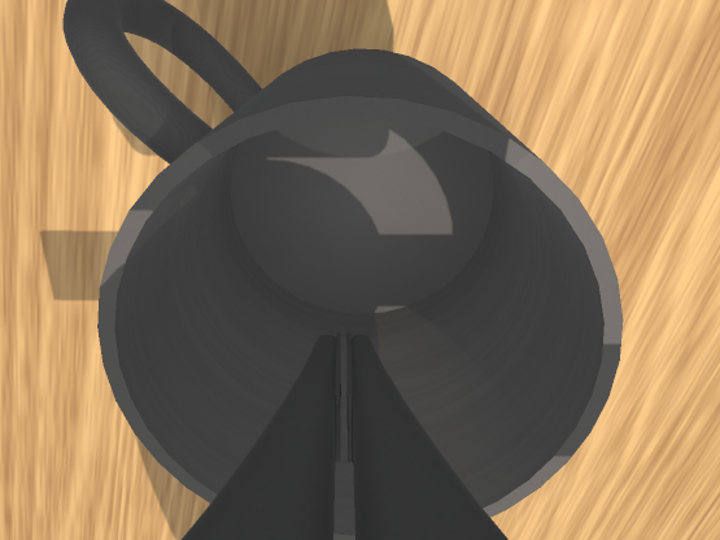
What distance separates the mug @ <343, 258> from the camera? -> roughly 7.7 inches
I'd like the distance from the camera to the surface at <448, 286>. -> roughly 7.7 inches
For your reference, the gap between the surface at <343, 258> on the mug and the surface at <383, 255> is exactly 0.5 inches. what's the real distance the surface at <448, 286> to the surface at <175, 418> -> roughly 3.9 inches
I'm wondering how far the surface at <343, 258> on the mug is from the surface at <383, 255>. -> 0.5 inches
